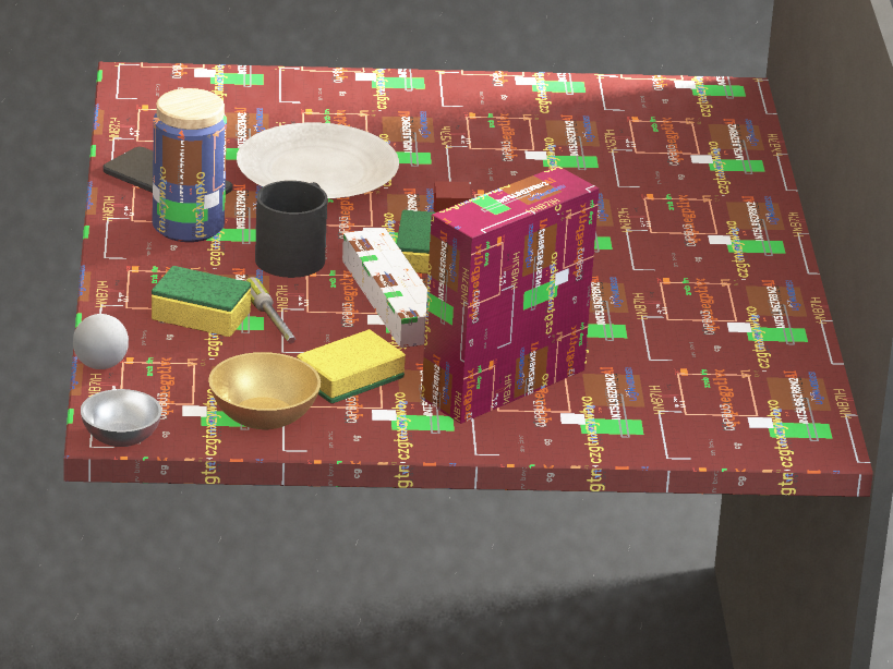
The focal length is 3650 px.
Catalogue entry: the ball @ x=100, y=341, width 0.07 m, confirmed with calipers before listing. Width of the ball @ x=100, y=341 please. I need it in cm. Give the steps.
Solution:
Actual size = 7.0 cm (from the question)
No estimate is needed, so the answer is 7.0 cm.
